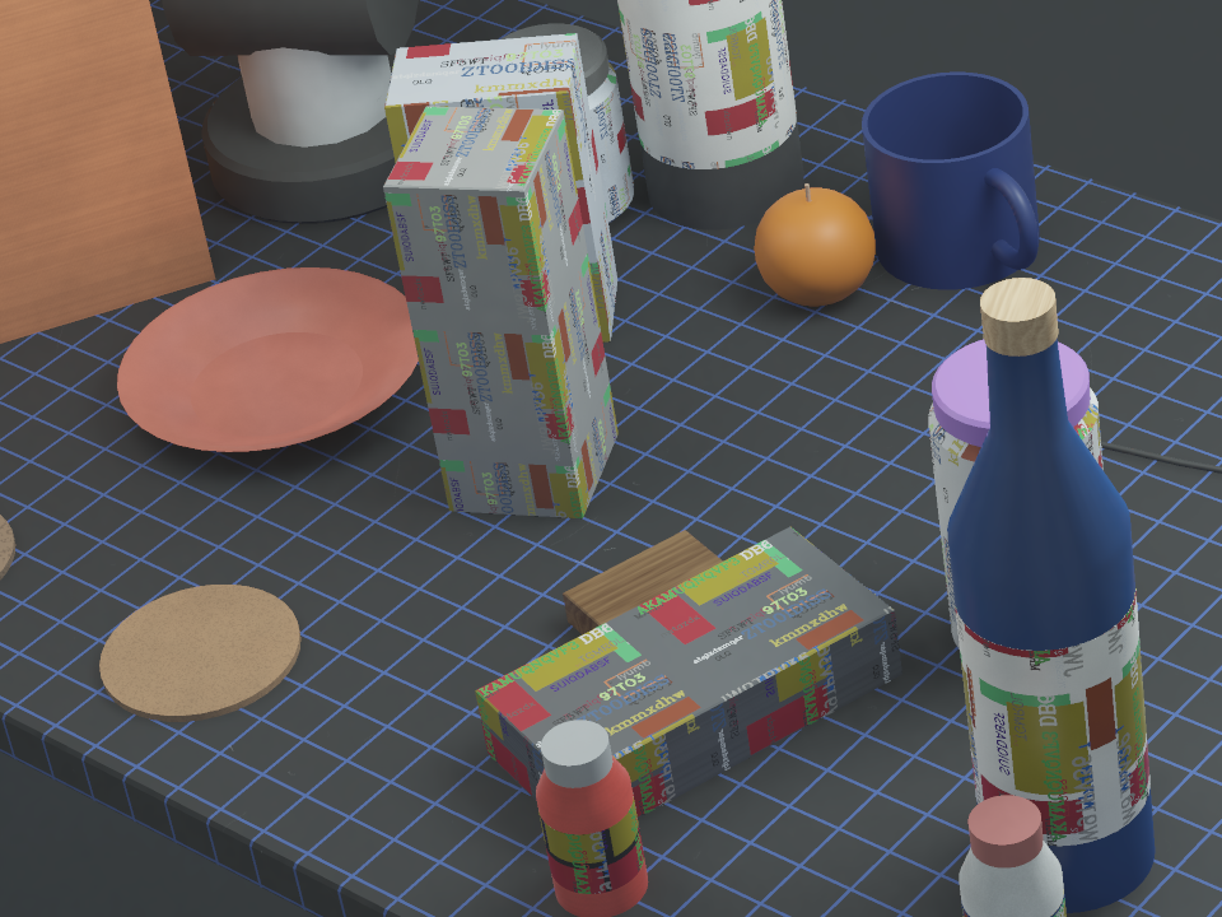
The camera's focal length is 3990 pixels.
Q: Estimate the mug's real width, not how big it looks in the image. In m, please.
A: For the mug, the width is 0.09 metres.
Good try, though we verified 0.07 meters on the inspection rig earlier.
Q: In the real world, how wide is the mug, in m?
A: Measured across, the mug comes to 0.07 metres.
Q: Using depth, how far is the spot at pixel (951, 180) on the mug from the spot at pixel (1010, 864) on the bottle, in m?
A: The straight-line distance between the spot at pixel (951, 180) on the mug and the spot at pixel (1010, 864) on the bottle is 0.44 metres.
